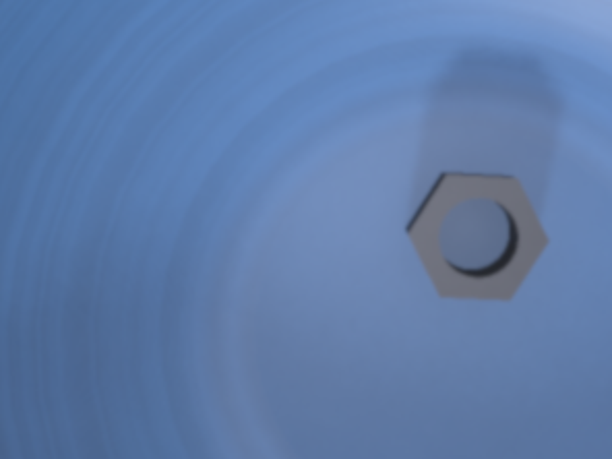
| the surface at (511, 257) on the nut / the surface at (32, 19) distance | 7.7cm |
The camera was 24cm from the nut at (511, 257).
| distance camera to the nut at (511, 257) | 24cm |
